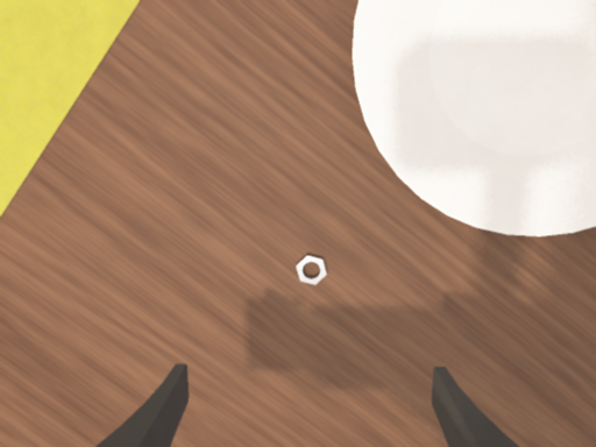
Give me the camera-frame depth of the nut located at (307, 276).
284 millimeters or so.

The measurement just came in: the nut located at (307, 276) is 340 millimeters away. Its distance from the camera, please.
The stated value is 340 millimeters.

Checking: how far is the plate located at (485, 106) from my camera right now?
312 millimeters from the camera.

